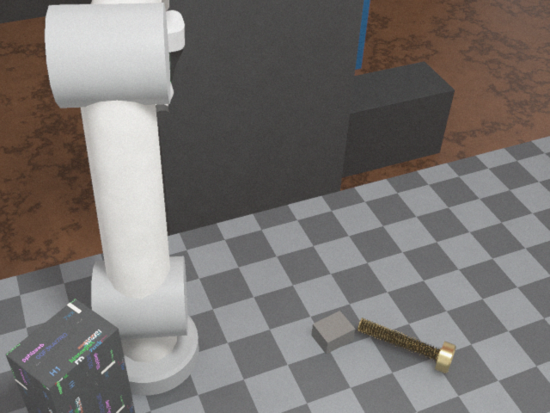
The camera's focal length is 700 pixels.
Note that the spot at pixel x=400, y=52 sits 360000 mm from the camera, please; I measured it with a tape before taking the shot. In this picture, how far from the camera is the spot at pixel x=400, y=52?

Roughly 2981 mm. The 360000 mm figure must have the wrong number or unit.

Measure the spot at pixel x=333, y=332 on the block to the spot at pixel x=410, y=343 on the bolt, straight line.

98 mm.

